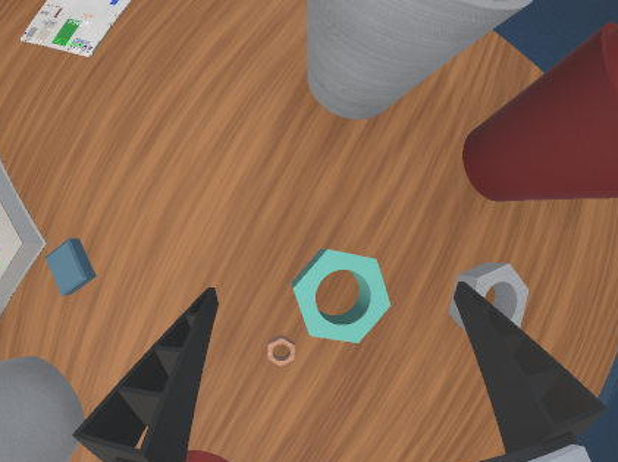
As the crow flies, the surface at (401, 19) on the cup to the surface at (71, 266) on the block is 0.17 m.
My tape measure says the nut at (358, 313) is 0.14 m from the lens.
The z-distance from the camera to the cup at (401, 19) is 0.07 m.
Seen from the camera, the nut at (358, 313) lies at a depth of 0.14 m.
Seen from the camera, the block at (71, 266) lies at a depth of 0.13 m.
